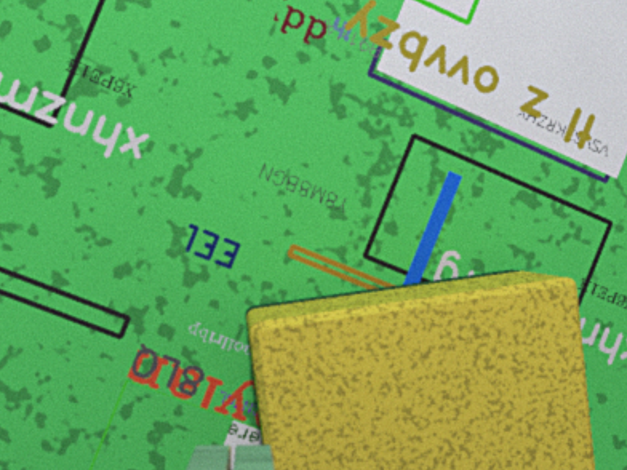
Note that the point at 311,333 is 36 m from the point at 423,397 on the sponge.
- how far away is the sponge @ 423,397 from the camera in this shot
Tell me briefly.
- It's 162 millimetres away.
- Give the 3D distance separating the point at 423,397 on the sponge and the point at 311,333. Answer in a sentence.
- It looks closer to 36 millimetres, so I'd double-check that 36 m.
